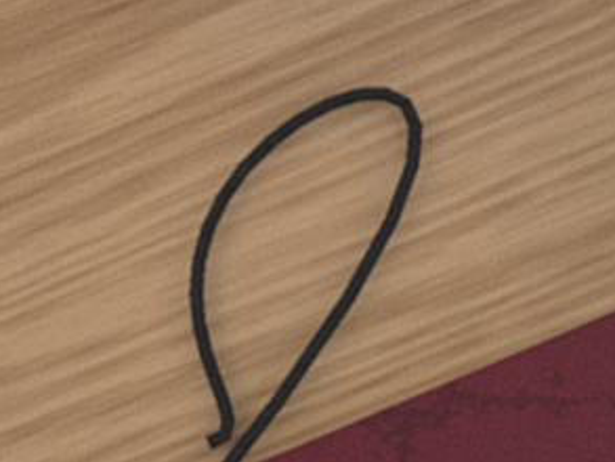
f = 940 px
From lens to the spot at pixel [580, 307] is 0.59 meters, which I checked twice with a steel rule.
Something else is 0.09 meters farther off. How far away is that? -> 0.68 meters
